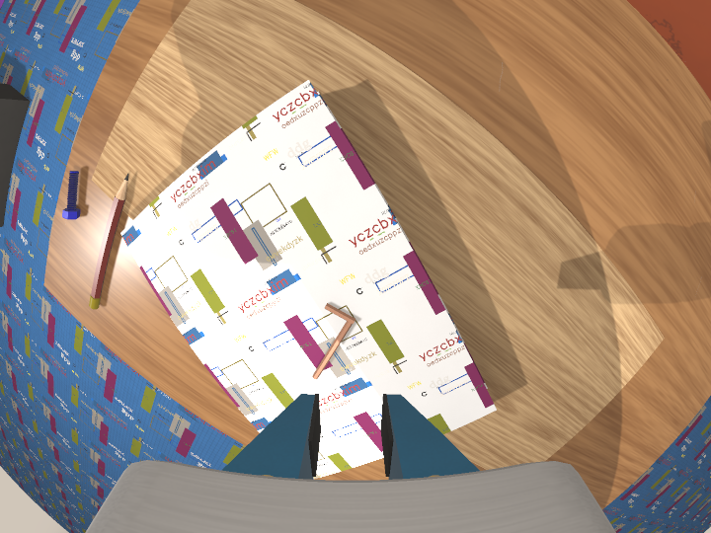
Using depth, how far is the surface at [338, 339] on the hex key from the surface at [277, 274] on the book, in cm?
roughly 5.3 cm
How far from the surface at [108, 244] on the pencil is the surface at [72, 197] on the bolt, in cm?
roughly 6 cm
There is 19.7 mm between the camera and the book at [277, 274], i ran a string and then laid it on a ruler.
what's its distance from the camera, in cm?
I think there's been a mix-up: it looks like 19.7 cm, not 19.7 mm.
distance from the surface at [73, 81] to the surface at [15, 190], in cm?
roughly 58.2 cm
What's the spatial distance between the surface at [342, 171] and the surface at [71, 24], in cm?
roughly 146.8 cm
